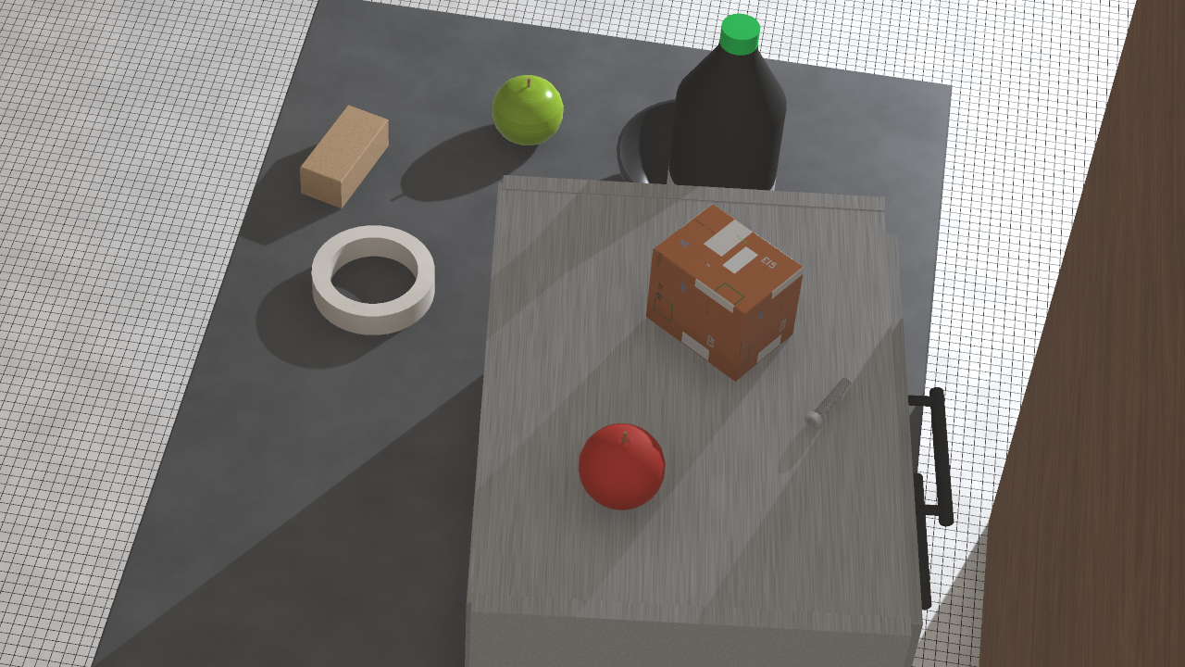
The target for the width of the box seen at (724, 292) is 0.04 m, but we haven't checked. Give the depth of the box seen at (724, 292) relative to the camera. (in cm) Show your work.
Actual size ≈ 12.1 cm
Opposite edges: (659, 244), (788, 337)
Size in pixels = sqrt((788 - 659)^2 + (337 - 244)^2) = 159 px
Focal length ≈ 2540 px
Depth = focal length * actual size / size in pixels = 2540 * 12.1 / 159 = 193.3 cm
